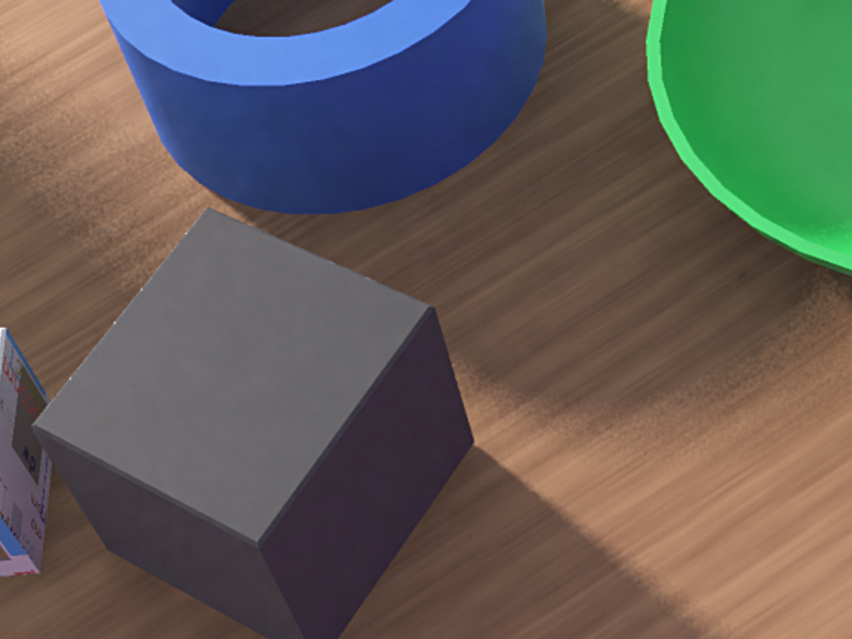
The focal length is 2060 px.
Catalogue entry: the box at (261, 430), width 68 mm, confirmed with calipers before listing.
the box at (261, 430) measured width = 68 mm.
